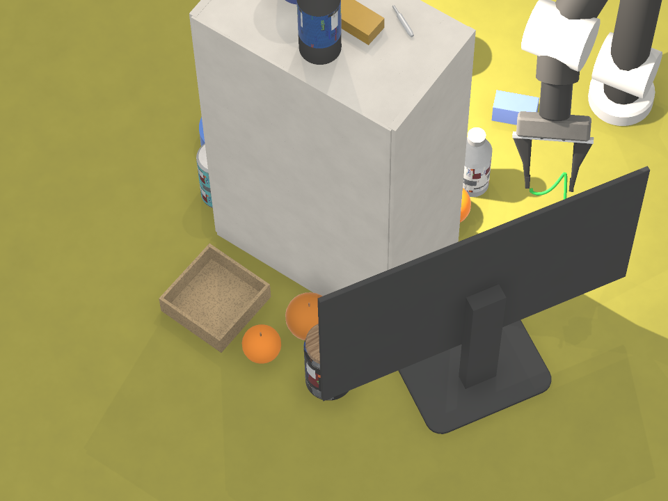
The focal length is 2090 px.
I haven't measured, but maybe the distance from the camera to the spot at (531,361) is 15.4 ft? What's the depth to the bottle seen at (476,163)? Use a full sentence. Measured from the camera, the bottle seen at (476,163) is 11.3 ft away.
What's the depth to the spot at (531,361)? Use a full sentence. The range from the camera to the spot at (531,361) is 11.1 ft.
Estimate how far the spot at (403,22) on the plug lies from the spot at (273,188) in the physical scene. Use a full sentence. The Euclidean distance from the spot at (403,22) on the plug to the spot at (273,188) measures 1.4 ft.
